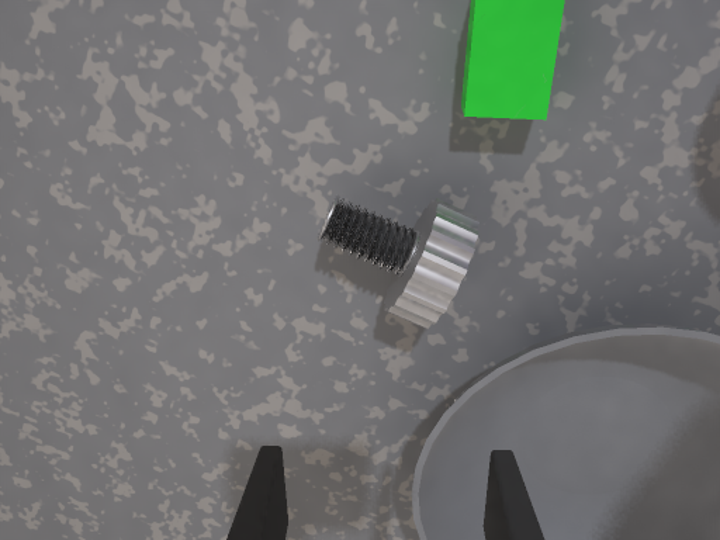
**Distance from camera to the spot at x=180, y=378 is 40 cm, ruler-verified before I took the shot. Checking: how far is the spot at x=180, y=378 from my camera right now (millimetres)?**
400 mm

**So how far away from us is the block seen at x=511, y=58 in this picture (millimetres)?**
272 mm

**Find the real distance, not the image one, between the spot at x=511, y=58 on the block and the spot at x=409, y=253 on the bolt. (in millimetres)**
101 mm

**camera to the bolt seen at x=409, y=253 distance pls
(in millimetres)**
300 mm

